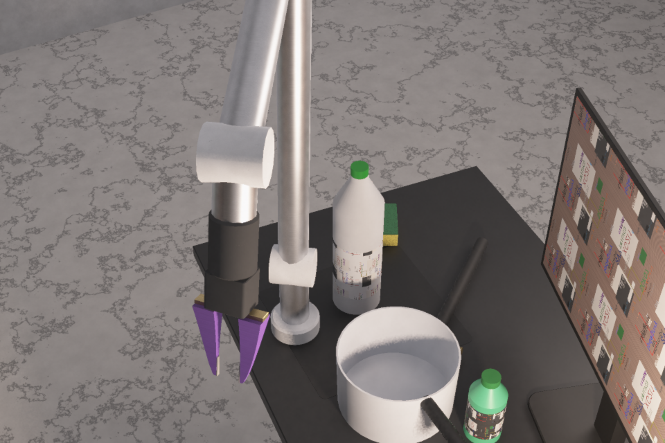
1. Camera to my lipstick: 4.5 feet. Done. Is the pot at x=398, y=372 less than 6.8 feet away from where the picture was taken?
yes
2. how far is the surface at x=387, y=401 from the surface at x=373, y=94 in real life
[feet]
Close to 7.5 feet.
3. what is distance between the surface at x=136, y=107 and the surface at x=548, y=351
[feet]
7.4 feet or so.
